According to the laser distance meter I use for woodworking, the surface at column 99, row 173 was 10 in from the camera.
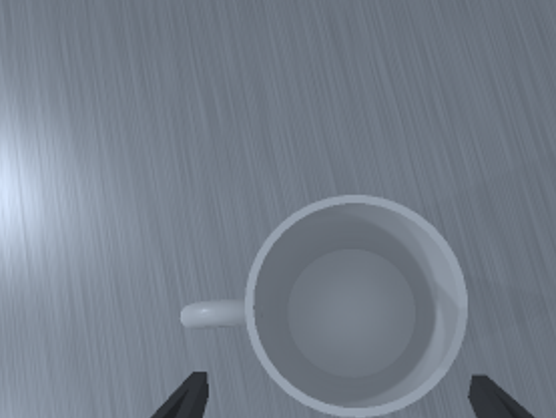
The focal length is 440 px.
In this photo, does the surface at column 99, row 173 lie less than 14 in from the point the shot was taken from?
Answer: yes
